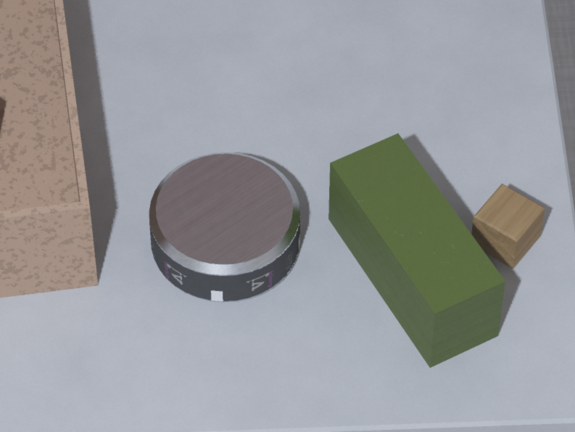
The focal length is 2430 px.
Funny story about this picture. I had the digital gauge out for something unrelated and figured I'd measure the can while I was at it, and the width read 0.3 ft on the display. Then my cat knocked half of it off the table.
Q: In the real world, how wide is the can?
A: 0.3 ft.
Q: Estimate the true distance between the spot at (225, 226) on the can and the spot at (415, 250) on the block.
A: 0.4 ft.
